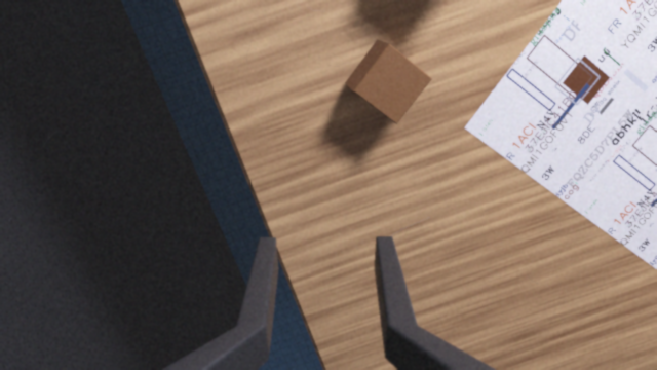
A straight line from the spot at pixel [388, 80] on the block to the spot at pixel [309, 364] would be 1277mm long.
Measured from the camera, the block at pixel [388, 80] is 225mm away.
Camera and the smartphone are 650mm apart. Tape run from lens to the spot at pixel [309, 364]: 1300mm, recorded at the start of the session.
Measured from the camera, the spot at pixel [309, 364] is 1300mm away.
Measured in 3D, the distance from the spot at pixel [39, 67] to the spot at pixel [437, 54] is 483mm.
